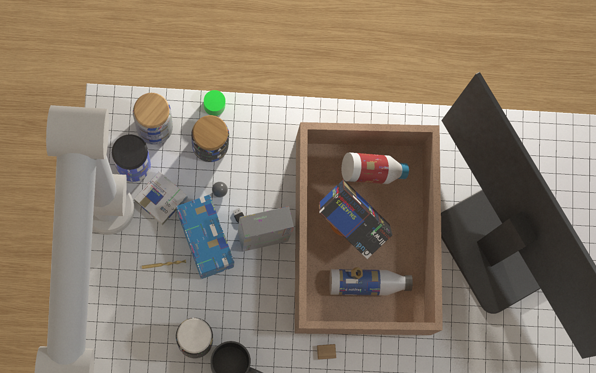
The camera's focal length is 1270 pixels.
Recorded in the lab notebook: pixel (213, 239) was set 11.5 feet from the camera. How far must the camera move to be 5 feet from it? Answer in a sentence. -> It works out to 6.5 feet.
